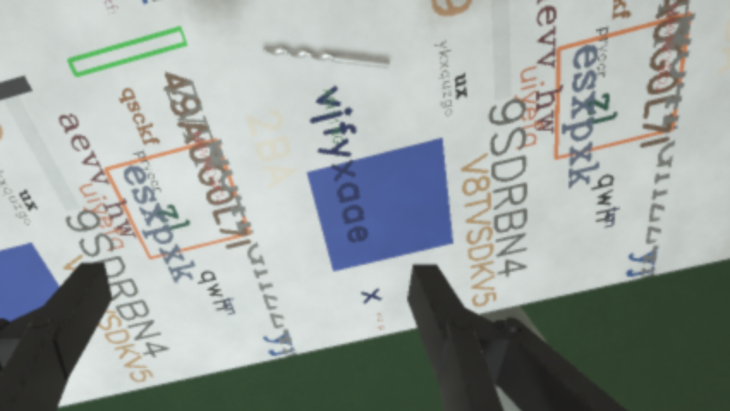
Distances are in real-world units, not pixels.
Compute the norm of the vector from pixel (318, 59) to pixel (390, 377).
Approximately 1312 mm.
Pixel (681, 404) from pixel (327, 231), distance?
Approximately 1867 mm.
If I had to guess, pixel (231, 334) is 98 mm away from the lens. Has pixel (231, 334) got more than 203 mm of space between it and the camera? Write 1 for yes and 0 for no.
1
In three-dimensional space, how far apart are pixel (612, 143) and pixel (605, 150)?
Approximately 6 mm.
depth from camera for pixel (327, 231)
Approximately 343 mm.
